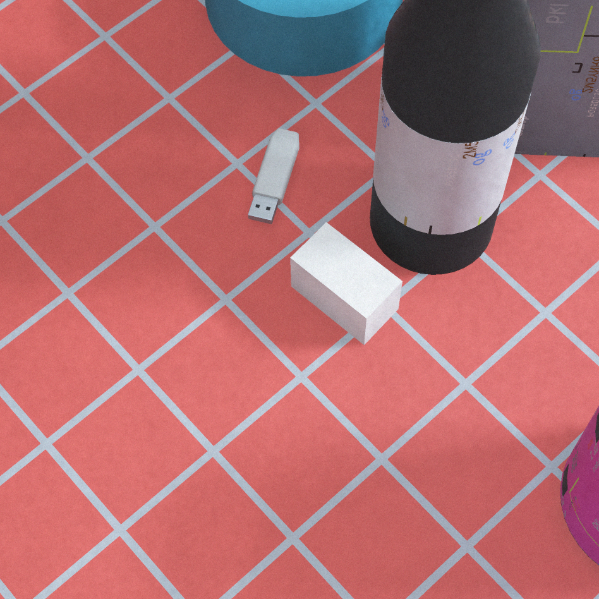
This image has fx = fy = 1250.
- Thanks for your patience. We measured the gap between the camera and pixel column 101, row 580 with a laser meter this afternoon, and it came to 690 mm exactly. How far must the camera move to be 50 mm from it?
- 640 mm.
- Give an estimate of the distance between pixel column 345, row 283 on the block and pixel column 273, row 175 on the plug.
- 103 mm.
